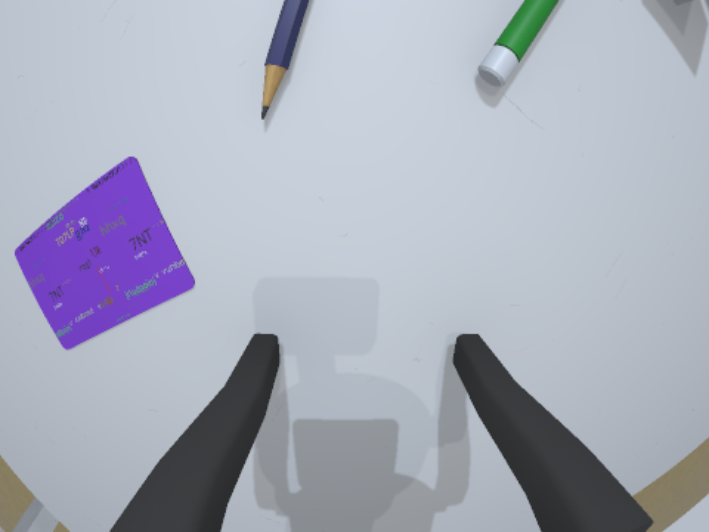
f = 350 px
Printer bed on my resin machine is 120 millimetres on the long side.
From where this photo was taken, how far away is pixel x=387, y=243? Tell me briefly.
Maybe 120 millimetres.
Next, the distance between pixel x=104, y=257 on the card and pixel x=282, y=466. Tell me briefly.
Roughly 123 millimetres.
